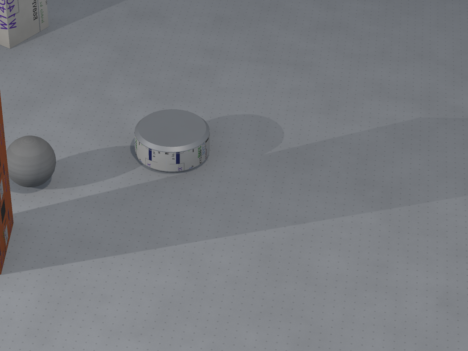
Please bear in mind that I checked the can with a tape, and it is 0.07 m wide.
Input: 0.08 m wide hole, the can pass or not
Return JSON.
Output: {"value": true}
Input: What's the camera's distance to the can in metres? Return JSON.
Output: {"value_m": 1.17}
